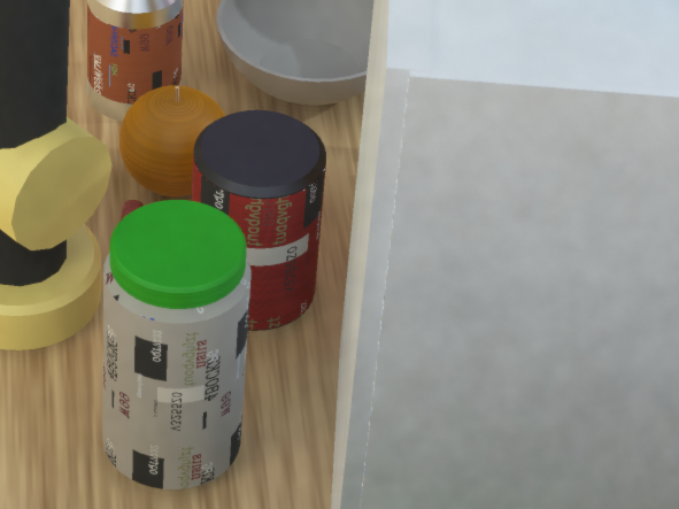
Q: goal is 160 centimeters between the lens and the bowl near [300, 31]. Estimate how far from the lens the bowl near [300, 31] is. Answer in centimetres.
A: approx. 155.8 centimeters
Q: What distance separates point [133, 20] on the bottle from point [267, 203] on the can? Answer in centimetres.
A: approx. 20.3 centimeters
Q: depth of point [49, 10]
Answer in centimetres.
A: approx. 120.8 centimeters
